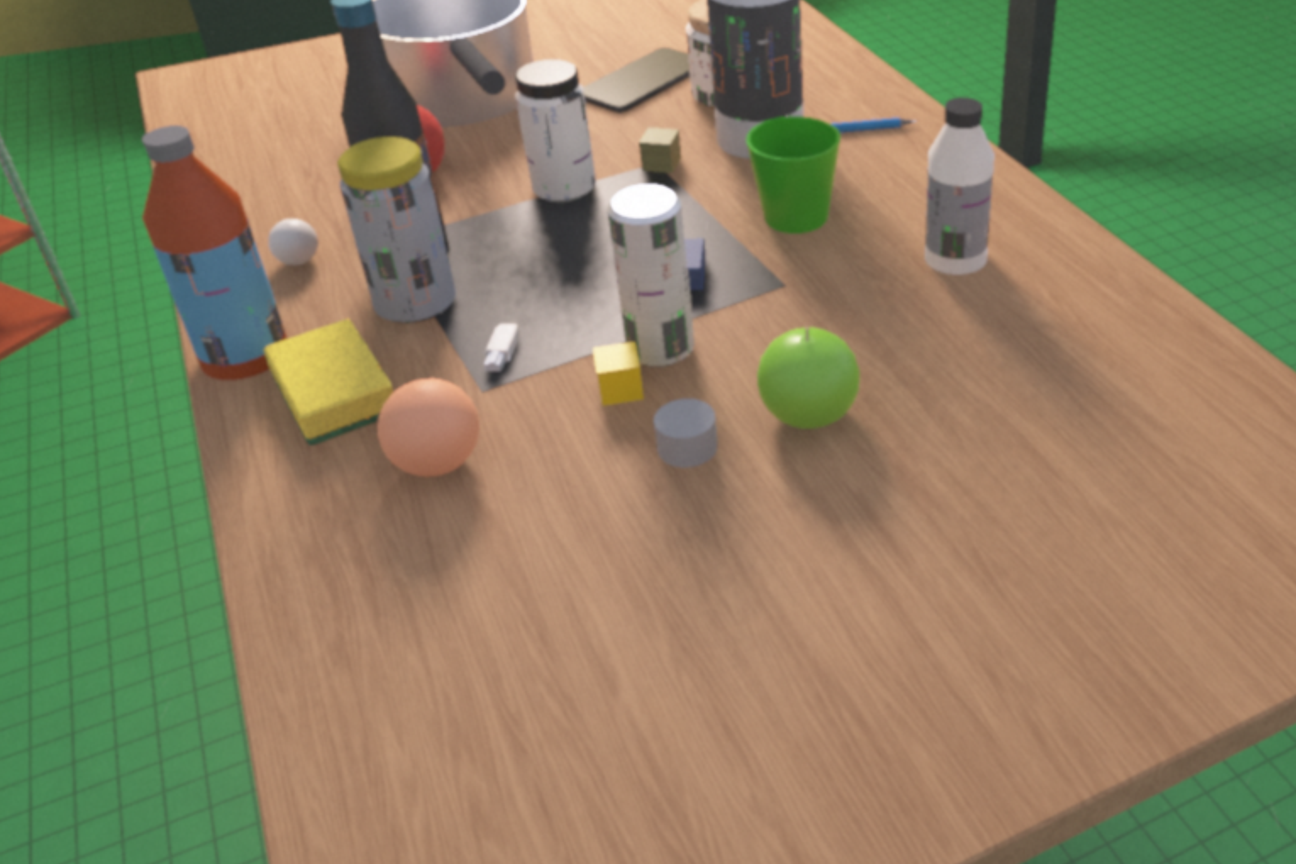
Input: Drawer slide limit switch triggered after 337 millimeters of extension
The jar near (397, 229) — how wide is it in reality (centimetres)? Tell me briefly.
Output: Just about 6.3 cm.
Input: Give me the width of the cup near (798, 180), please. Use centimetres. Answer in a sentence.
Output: I'd put it at 6.9 cm.
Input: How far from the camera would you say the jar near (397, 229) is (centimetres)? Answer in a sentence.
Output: Its depth is about 97.1 cm.
